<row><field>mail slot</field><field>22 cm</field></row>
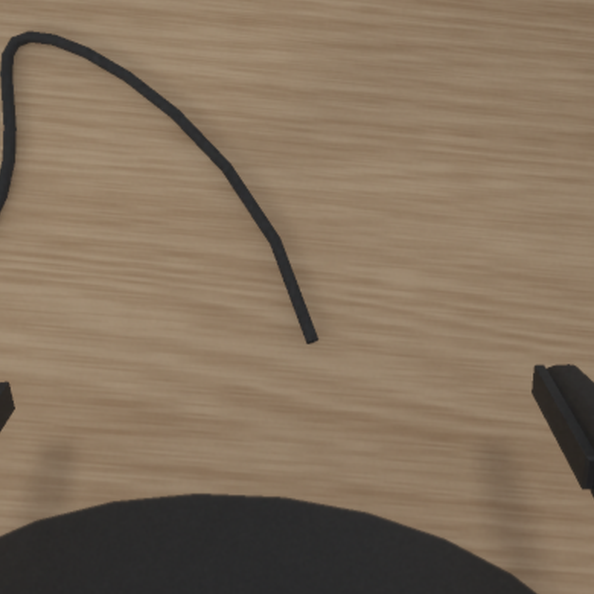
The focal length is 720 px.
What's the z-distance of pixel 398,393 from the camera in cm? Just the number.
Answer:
20.3
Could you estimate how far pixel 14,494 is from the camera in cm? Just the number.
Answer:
18.6
